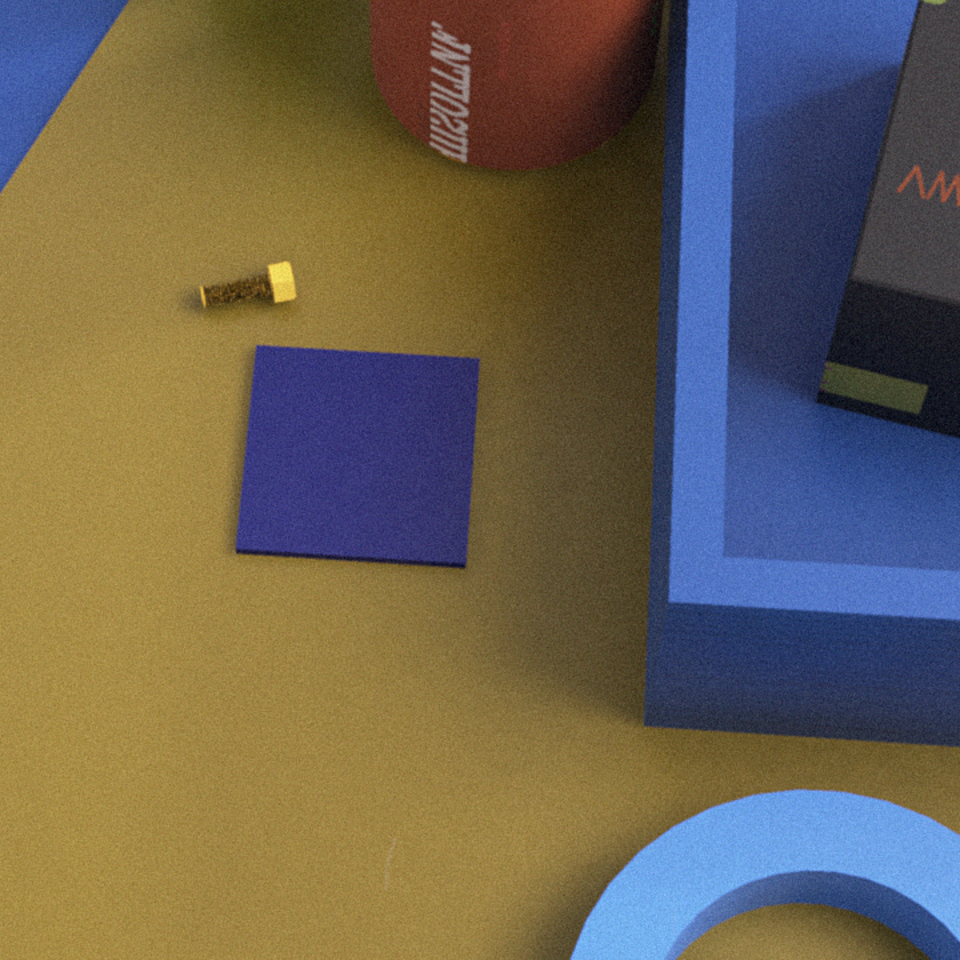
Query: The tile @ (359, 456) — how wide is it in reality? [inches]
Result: 2.2 inches
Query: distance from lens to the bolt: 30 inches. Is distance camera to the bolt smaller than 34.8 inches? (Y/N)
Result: Y
